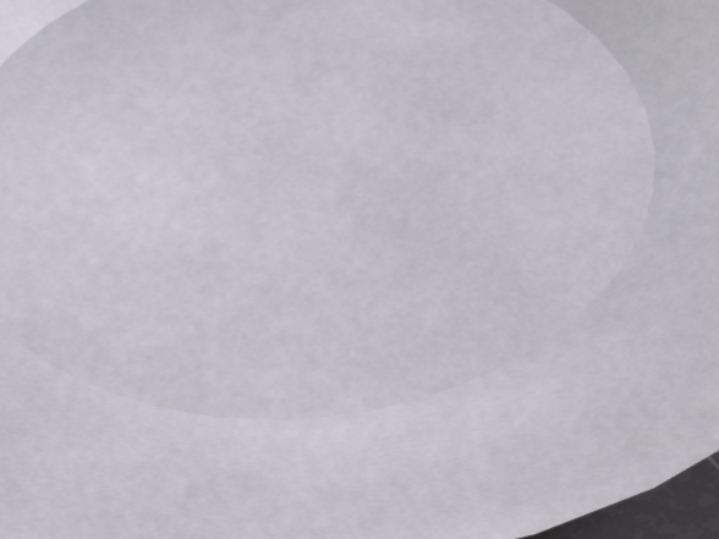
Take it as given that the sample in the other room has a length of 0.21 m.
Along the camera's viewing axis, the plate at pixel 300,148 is 0.364 m out.
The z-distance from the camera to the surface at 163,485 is 0.31 m.
